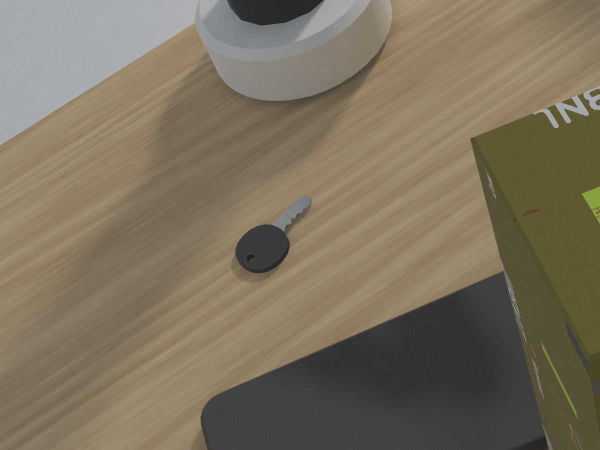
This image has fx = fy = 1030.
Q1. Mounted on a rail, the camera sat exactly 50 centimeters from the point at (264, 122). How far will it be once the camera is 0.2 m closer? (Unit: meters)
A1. That comes to 0.3 m.

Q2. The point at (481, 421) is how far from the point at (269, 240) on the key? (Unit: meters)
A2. It comes to 0.131 m.

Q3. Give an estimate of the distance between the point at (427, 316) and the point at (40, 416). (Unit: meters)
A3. It comes to 0.168 m.

